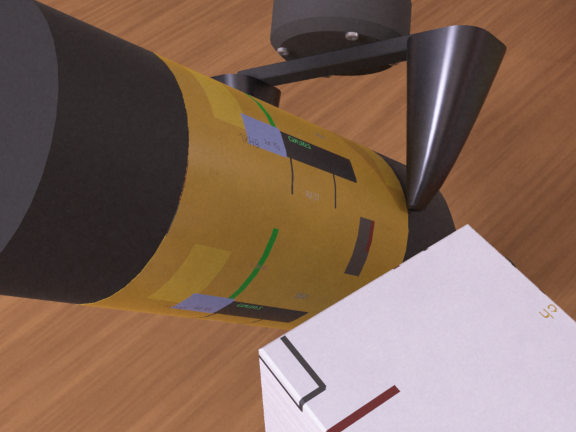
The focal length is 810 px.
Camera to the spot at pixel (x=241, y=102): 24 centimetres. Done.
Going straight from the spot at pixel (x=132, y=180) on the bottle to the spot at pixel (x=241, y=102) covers 5.6 centimetres.
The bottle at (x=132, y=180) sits 19.6 centimetres from the camera.
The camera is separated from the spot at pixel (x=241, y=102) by 24 centimetres.
